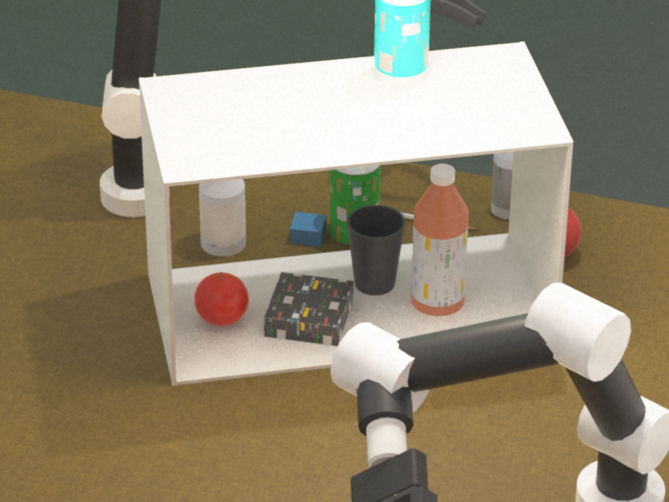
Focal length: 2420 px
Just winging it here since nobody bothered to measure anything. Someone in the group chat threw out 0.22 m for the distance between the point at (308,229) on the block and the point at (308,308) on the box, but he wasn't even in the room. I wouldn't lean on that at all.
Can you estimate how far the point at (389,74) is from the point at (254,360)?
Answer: 0.39 m
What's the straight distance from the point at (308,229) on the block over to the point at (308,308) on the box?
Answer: 0.19 m
